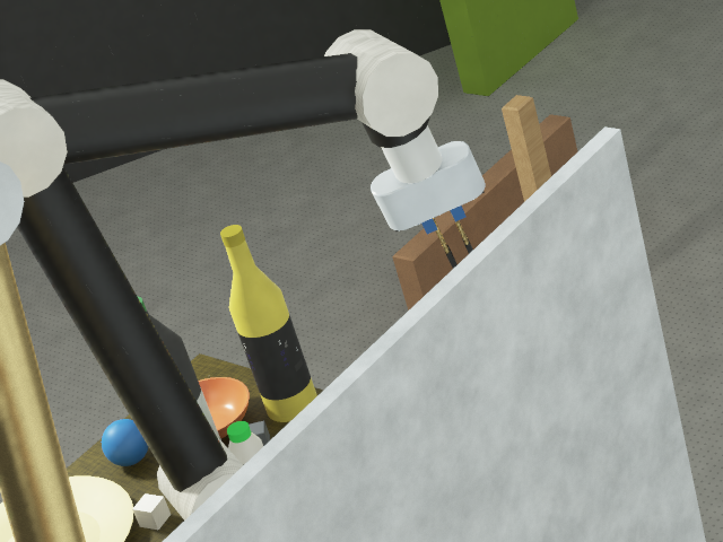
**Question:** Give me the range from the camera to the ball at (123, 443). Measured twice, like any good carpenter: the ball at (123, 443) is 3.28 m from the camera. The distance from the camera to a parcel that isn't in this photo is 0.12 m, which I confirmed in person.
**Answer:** According to the information above, 3.28 m.

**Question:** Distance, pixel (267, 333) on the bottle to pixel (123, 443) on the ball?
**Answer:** I get 0.35 m.

